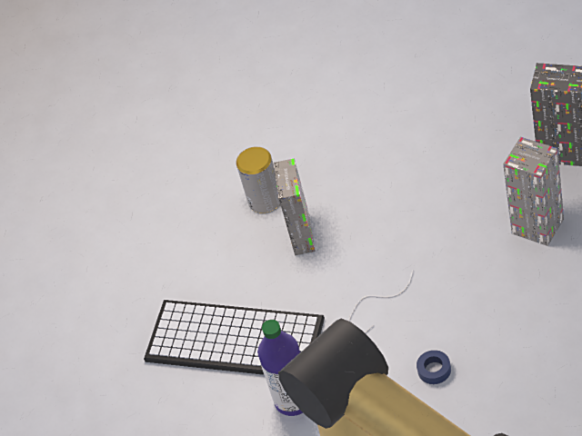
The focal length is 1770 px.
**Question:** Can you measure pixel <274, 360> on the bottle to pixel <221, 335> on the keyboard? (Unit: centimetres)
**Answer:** Around 25cm.

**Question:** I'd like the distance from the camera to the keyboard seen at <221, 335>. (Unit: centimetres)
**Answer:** Around 313cm.

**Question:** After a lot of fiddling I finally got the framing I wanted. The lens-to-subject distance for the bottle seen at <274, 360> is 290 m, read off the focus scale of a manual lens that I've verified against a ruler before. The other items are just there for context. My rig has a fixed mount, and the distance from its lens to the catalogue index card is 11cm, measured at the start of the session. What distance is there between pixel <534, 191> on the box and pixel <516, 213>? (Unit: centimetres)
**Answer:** Around 9cm.

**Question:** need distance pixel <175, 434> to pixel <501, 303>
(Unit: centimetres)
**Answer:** Around 61cm.

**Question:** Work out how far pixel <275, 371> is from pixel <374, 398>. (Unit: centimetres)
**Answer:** Around 51cm.

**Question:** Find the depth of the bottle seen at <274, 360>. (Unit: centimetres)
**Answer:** Roughly 290cm. The 290 m figure must have the wrong number or unit.

